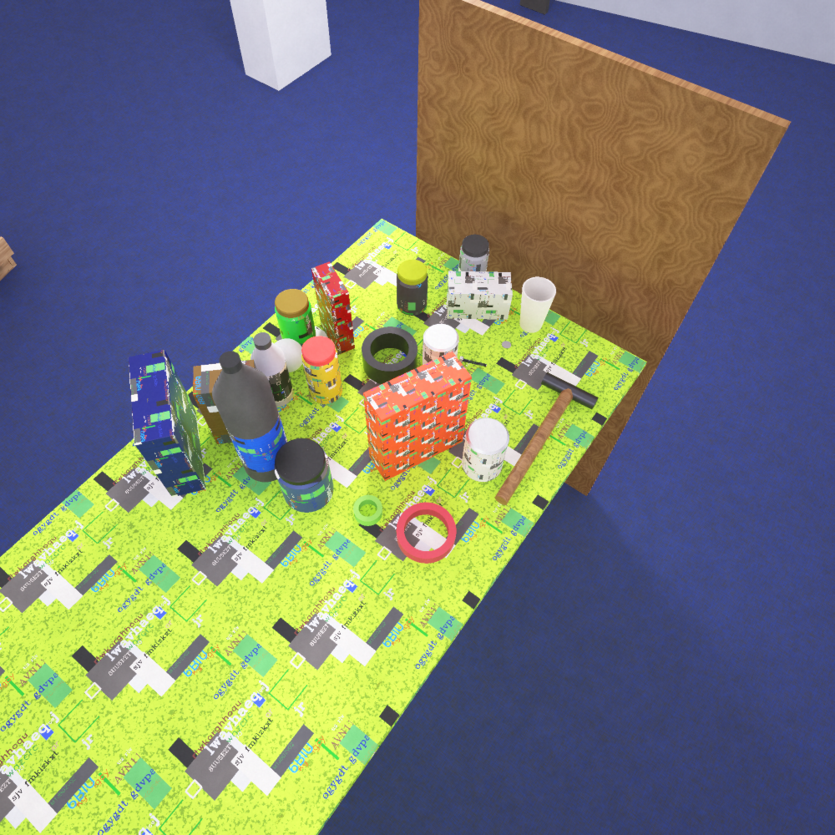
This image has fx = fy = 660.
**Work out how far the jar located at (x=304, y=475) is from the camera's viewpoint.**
1.074 m

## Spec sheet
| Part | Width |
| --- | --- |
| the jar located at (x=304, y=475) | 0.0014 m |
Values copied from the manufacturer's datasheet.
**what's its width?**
About 0.085 m, going by the photo. Is 0.0014 m a typo?

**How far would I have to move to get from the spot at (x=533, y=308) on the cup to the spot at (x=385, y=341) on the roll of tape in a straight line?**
0.303 m

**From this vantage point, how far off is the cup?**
1.314 m

